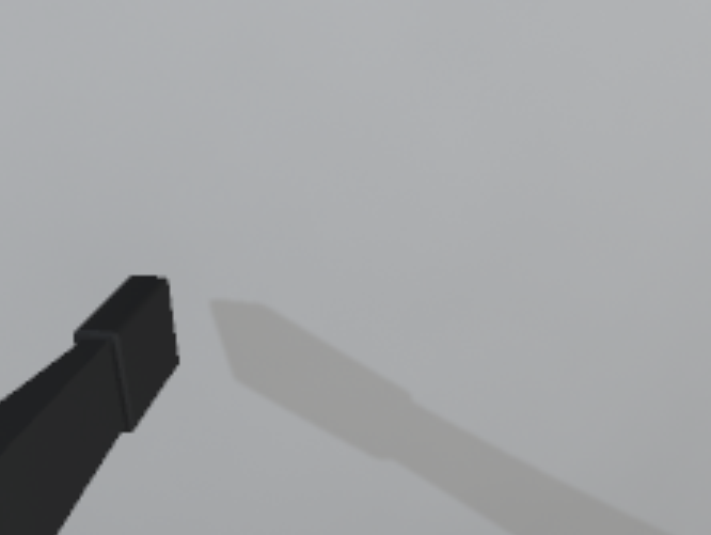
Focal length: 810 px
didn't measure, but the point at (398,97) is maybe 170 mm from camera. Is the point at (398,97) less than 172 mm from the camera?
yes
